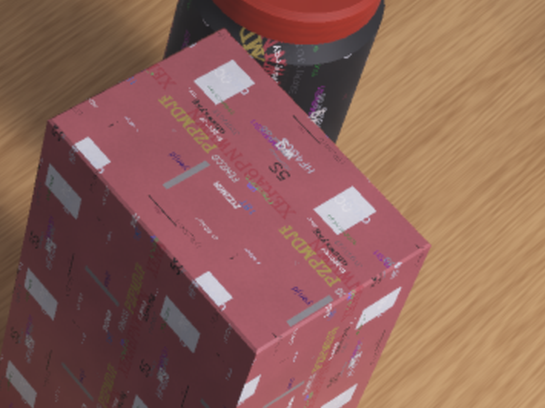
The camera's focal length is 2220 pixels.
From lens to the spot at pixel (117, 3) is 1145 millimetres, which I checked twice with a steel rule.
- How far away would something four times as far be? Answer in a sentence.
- That comes to 4580 millimetres.
